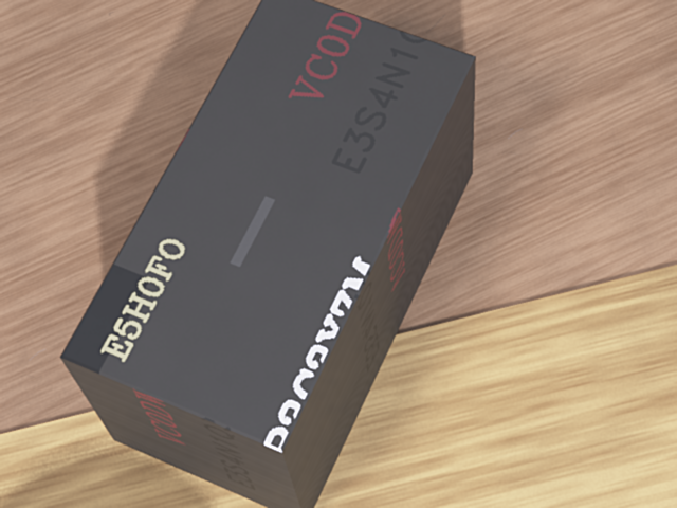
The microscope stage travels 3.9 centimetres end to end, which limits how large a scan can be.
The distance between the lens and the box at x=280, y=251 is 42.5 centimetres.
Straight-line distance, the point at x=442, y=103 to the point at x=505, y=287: 8.4 centimetres.
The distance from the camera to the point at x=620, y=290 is 49.4 centimetres.
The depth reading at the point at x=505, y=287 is 50 centimetres.
